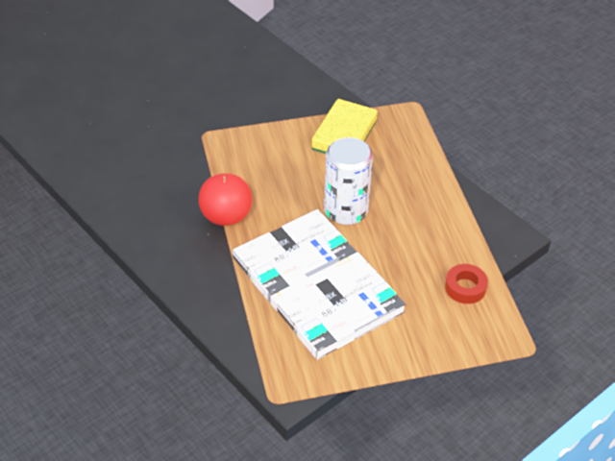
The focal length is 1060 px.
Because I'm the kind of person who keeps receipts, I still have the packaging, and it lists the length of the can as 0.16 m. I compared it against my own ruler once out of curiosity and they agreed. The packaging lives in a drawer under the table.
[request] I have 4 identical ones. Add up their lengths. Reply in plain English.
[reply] That would be 0.64 m.
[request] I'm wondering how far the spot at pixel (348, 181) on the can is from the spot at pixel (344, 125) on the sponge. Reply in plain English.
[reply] 0.26 m
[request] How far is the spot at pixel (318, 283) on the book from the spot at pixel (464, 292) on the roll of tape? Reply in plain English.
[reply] Straight line: 0.25 m.
